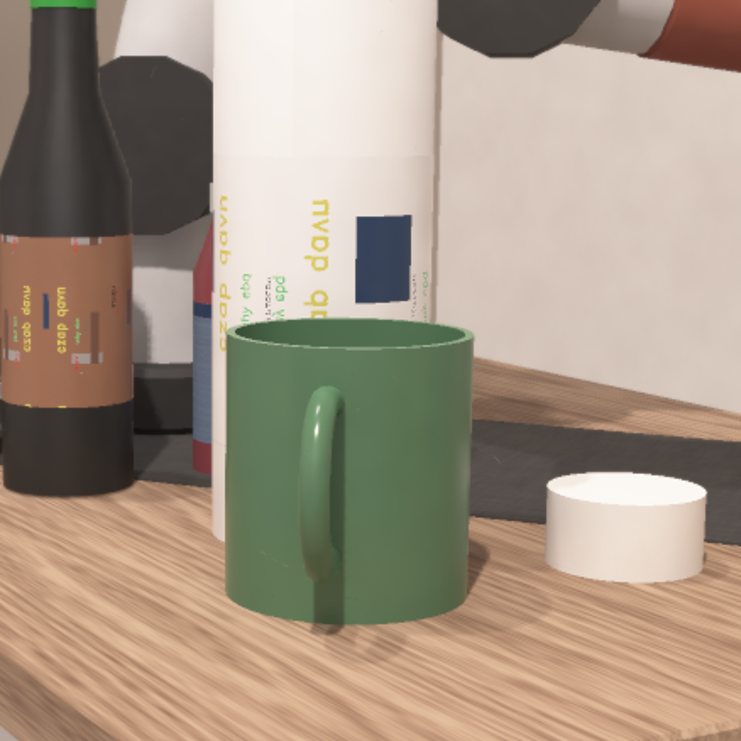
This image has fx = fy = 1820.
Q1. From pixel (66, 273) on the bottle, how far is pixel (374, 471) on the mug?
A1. 23.3 centimetres

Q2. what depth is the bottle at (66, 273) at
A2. 79.3 centimetres

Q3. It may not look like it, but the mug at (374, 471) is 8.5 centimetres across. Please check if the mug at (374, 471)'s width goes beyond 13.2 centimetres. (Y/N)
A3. N

